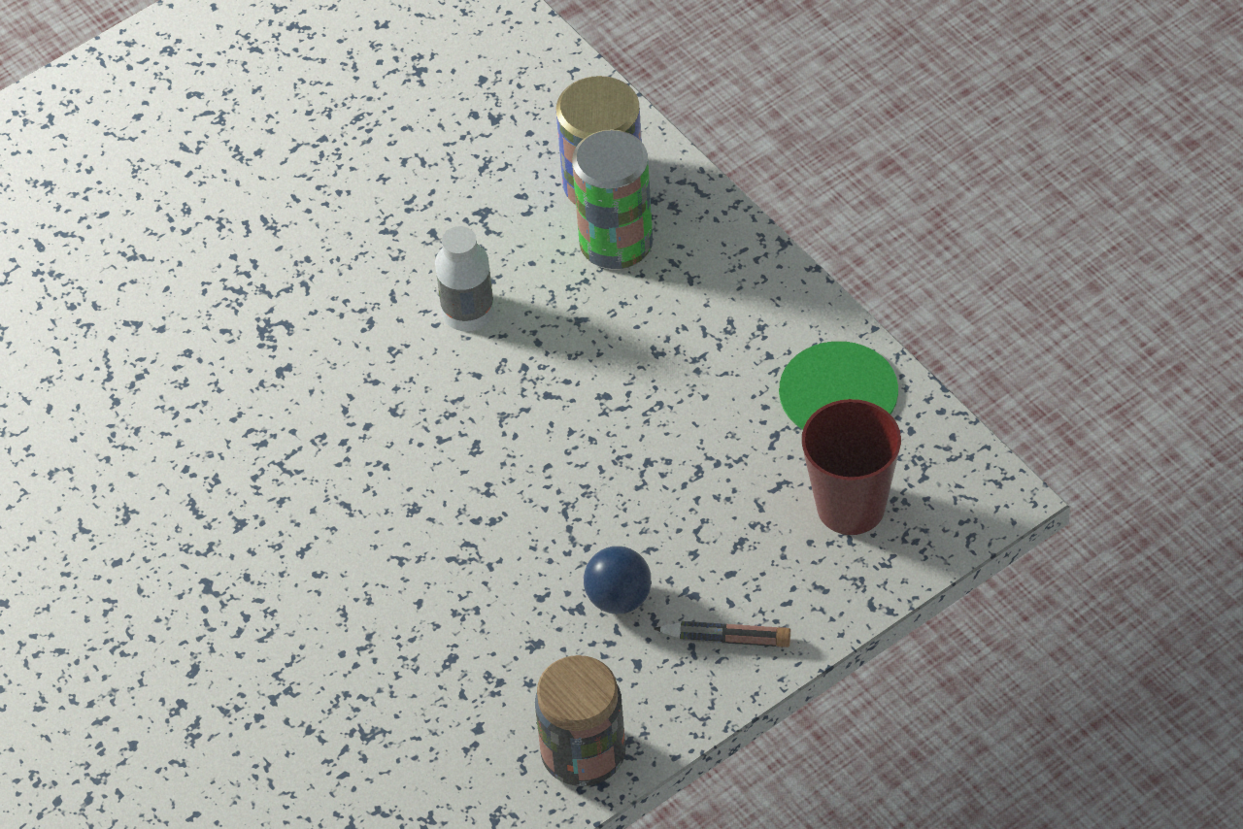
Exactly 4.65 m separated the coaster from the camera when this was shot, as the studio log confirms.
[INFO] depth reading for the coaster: 4.65 m
